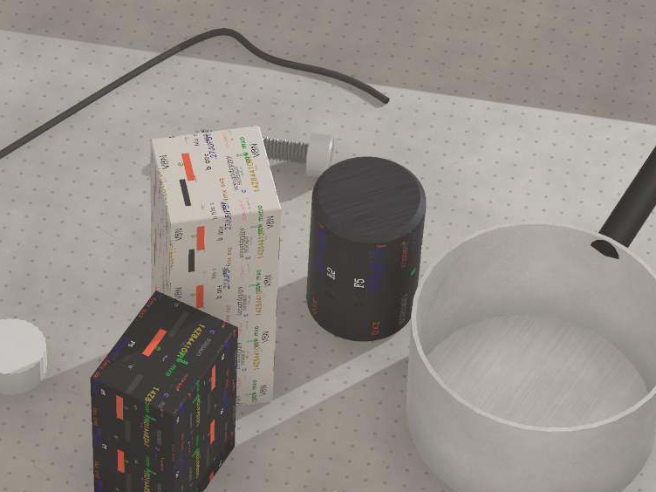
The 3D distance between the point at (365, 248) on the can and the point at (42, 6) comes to 39 centimeters.
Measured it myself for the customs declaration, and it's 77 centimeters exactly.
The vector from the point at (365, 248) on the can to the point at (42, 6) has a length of 77 centimeters.
